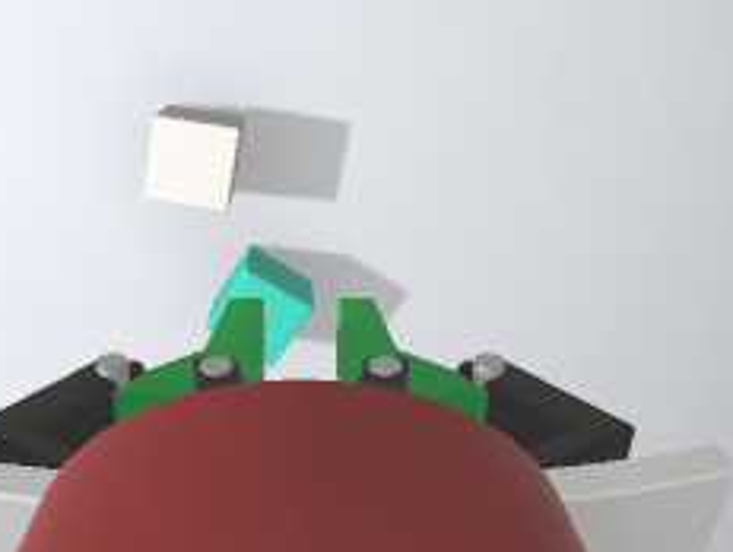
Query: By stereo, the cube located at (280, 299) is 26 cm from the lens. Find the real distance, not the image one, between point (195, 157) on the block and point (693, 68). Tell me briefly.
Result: Straight line: 22 cm.
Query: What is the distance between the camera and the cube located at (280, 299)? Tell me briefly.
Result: Using the given value, 26 cm.
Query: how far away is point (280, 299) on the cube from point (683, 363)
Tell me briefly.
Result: It comes to 21 cm.
